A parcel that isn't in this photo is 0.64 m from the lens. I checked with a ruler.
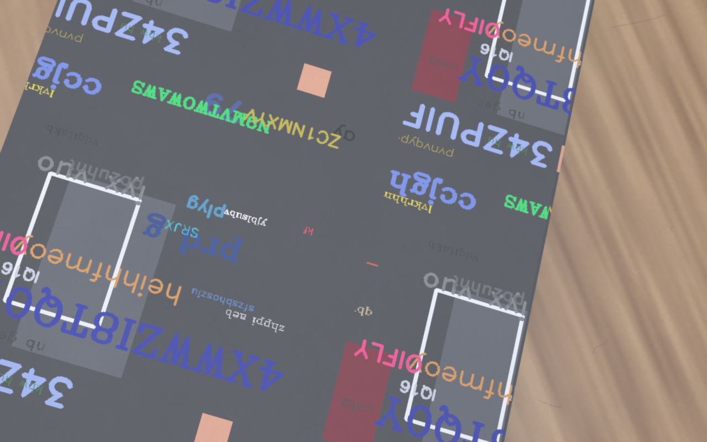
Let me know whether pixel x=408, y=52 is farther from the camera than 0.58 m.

no

